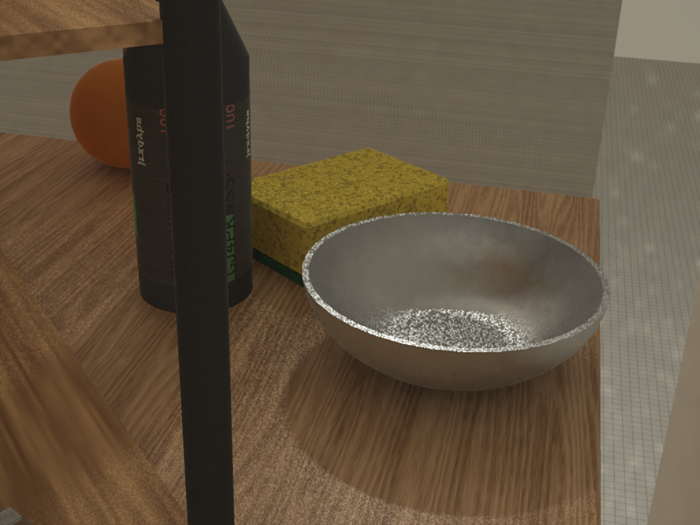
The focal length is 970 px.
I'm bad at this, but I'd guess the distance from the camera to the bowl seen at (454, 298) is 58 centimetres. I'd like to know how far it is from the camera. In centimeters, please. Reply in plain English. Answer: Along the camera's viewing axis, the bowl seen at (454, 298) is 50 centimetres out.
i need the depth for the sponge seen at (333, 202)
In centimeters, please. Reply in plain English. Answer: The sponge seen at (333, 202) has a depth from the camera of 53 centimetres.
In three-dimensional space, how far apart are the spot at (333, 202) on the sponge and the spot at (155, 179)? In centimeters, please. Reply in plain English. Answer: Going straight from the spot at (333, 202) on the sponge to the spot at (155, 179) covers 10.9 centimetres.
